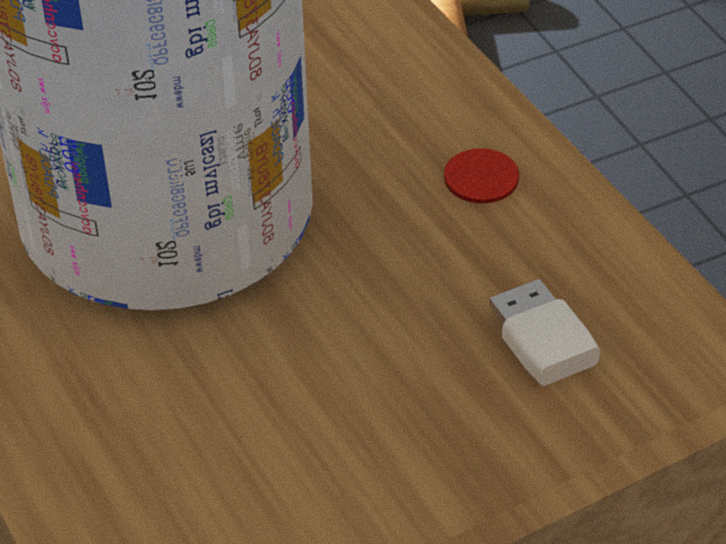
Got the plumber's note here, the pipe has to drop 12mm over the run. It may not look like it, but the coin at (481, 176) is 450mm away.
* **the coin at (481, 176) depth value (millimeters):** 450
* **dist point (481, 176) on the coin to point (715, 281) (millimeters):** 500
